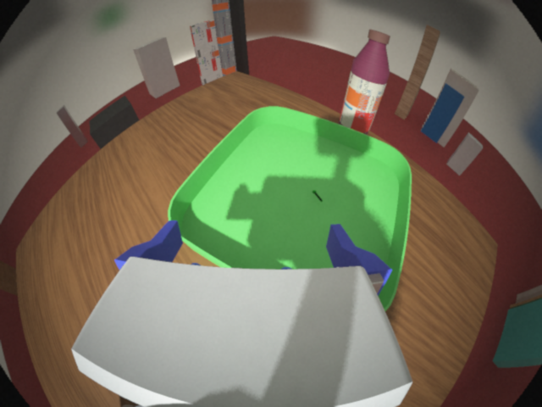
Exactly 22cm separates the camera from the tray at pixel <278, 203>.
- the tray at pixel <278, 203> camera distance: 22cm
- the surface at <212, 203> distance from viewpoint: 22cm
